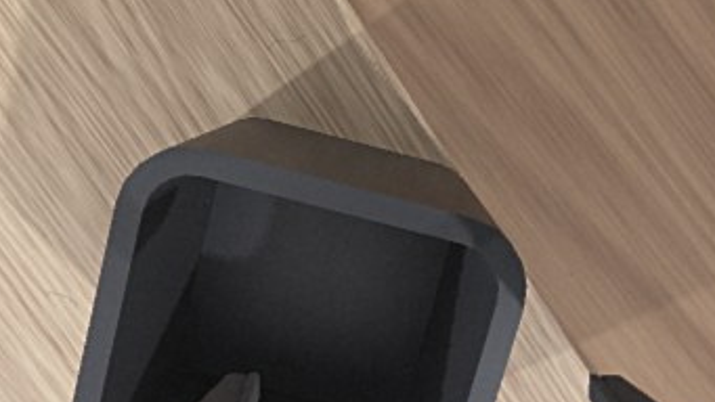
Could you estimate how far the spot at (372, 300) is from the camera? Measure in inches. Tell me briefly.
9.5 inches or so.
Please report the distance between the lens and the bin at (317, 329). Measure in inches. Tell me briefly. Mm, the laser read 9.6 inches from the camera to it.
9.6 inches.
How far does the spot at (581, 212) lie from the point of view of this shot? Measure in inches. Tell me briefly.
That's 9.4 inches.
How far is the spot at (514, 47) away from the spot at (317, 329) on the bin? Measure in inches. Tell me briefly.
4.4 inches
